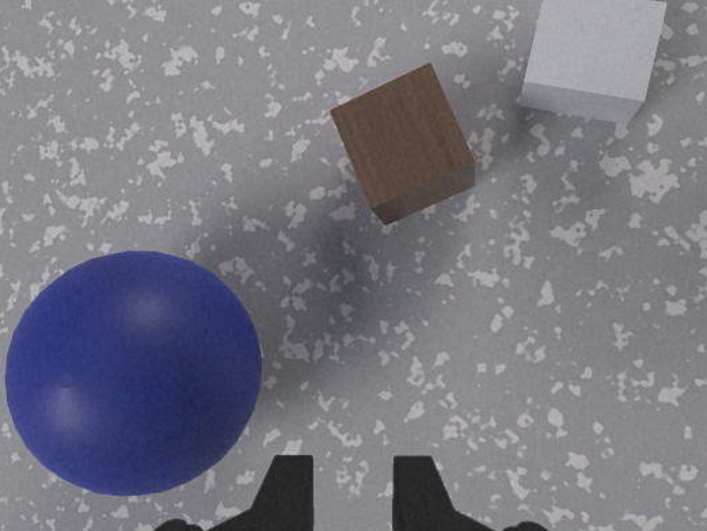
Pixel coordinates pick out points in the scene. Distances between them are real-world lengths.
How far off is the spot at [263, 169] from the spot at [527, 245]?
roughly 88 mm
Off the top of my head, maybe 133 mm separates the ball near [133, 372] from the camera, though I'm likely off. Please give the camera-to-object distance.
roughly 145 mm
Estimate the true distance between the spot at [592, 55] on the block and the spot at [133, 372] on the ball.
roughly 145 mm
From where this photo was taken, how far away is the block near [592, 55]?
roughly 175 mm
